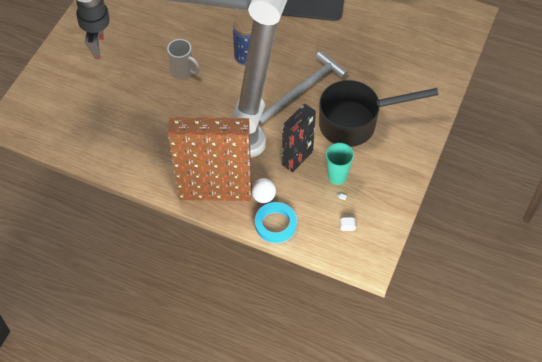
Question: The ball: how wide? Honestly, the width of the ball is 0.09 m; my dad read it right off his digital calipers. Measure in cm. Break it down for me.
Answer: True span = 9.0 cm (your figure)
No estimate is needed, so the answer is 9.0 cm.
